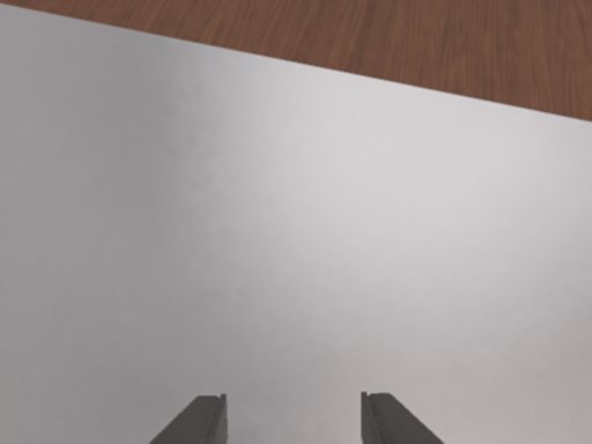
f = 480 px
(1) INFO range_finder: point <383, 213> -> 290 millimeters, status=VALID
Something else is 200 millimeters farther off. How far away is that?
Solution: 490 millimeters
